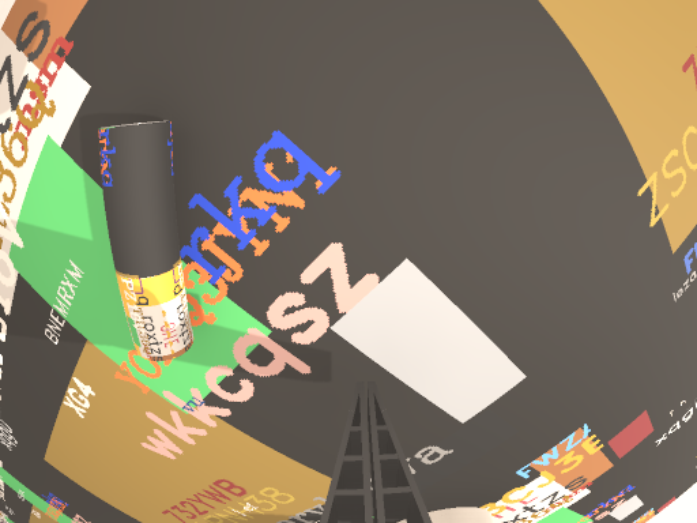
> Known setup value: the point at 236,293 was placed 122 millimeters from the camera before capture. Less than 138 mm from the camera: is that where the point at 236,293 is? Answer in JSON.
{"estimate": true}
